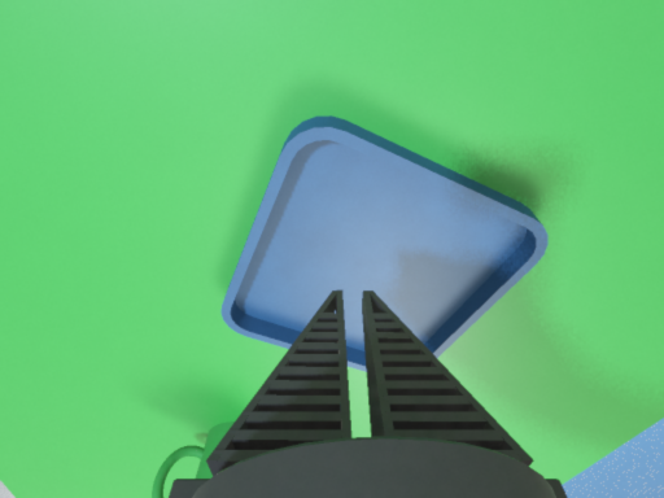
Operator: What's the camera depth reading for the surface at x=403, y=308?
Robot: 27.1 cm
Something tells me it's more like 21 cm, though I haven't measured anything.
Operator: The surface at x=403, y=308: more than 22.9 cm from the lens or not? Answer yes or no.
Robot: yes
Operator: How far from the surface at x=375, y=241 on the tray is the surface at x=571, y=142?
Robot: 12 cm
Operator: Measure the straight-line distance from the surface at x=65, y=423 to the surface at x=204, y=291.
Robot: 28.4 cm
